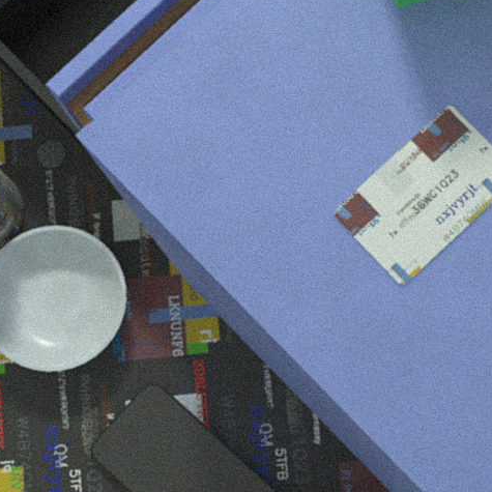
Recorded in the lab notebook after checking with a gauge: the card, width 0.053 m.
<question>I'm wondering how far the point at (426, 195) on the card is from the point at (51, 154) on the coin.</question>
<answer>0.563 m</answer>
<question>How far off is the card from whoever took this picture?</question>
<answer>1.019 m</answer>
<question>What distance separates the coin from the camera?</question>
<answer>1.505 m</answer>
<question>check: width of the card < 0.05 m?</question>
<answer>no</answer>
